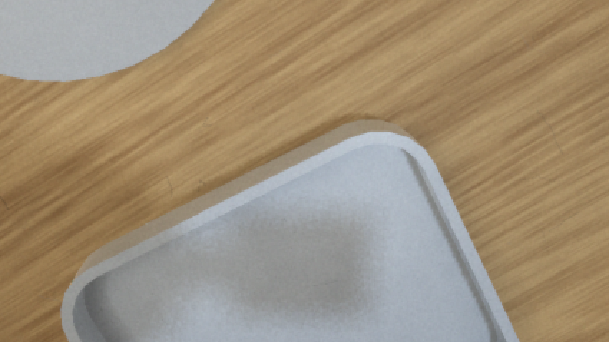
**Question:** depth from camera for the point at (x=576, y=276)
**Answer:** Roughly 189 mm

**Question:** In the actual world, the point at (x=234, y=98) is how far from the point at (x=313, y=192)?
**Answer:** Roughly 33 mm

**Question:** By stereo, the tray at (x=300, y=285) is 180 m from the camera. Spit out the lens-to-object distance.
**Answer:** It looks closer to 180 mm, so I'd double-check that 180 m.

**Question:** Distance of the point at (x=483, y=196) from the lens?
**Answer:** Roughly 180 mm

